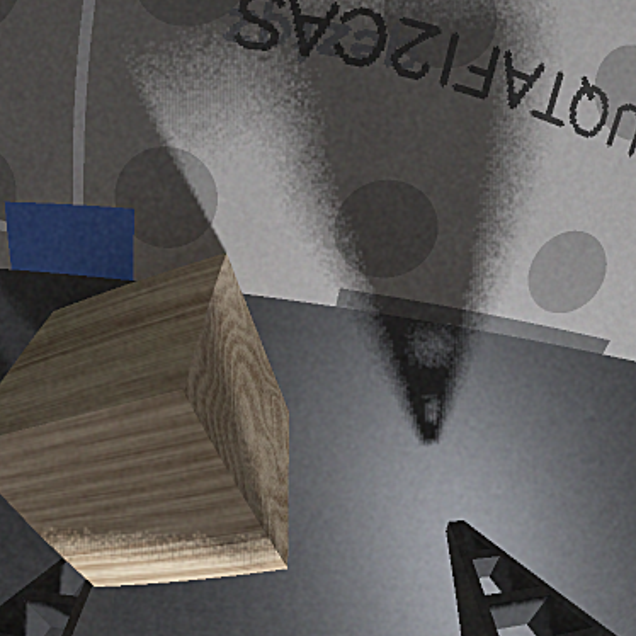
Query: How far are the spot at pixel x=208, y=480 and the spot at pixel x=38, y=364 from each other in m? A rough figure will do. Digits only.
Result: 0.04
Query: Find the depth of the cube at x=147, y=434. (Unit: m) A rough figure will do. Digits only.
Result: 0.06
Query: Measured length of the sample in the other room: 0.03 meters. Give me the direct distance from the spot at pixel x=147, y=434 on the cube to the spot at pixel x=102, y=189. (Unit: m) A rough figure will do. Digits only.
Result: 0.05
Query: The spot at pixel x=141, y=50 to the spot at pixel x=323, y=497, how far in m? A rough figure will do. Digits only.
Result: 0.12
